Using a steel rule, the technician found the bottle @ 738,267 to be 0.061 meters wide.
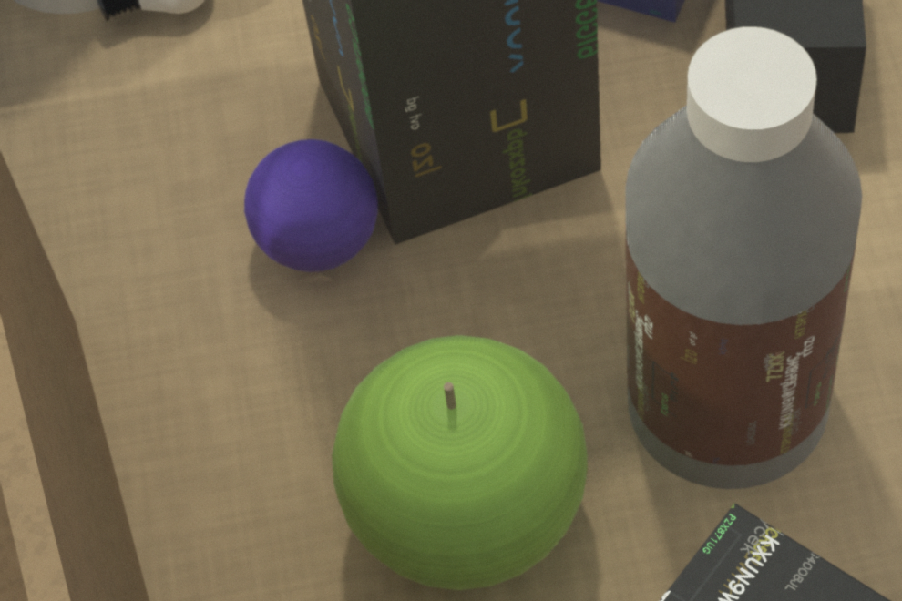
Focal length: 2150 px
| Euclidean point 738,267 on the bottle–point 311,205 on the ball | 0.169 meters |
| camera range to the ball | 0.663 meters |
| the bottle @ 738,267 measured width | 0.061 meters |
